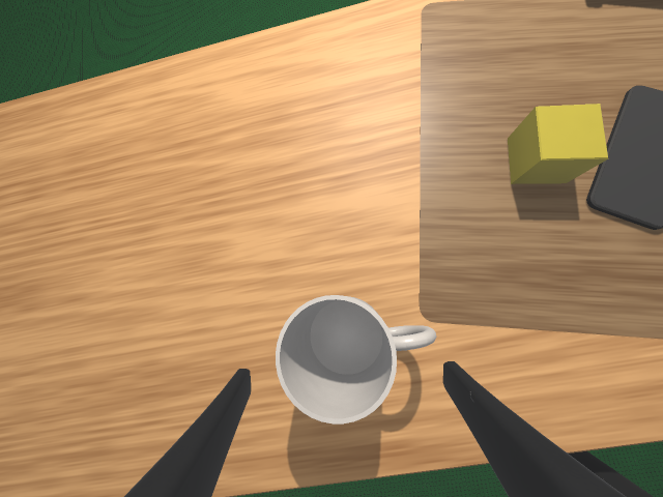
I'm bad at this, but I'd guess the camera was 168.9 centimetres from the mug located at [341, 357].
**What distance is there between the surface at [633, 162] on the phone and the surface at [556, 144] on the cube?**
Going straight from the surface at [633, 162] on the phone to the surface at [556, 144] on the cube covers 10.9 centimetres.

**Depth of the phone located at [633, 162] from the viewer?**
The z-distance from the camera to the phone located at [633, 162] is 27.8 centimetres.

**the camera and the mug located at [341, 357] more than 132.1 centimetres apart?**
no

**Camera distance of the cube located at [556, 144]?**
Along the camera's viewing axis, the cube located at [556, 144] is 24.5 centimetres out.

